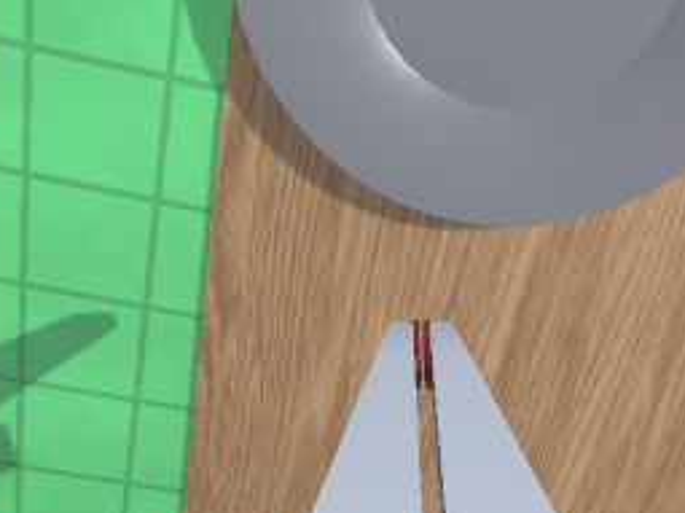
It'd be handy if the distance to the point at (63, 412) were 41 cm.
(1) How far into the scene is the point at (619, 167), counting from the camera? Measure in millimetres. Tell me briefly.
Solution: It's roughly 230 mm from the lens.
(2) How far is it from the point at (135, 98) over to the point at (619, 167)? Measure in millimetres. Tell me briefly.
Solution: approx 163 mm
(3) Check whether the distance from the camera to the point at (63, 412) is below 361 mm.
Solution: Yes
